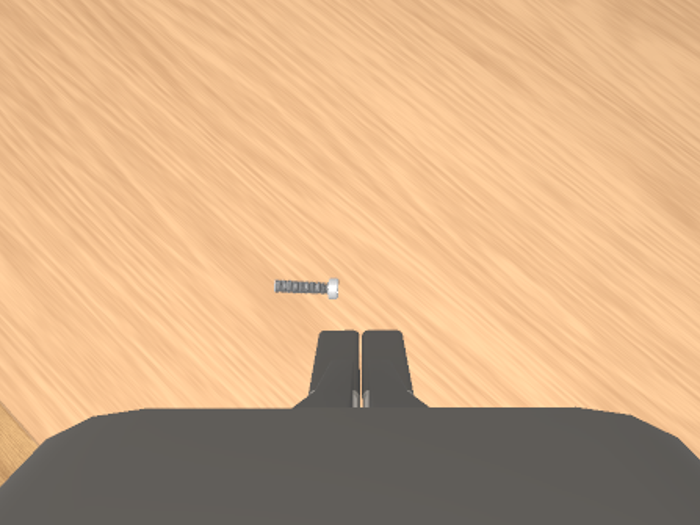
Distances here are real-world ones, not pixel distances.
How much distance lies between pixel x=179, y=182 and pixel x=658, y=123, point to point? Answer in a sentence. My estimate is 0.315 m.
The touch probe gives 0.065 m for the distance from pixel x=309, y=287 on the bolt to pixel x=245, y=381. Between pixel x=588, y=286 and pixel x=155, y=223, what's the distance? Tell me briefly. 0.269 m
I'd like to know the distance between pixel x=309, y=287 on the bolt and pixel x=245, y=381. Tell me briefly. Using the given value, 0.065 m.
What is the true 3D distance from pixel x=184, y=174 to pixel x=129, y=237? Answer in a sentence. It comes to 0.052 m.
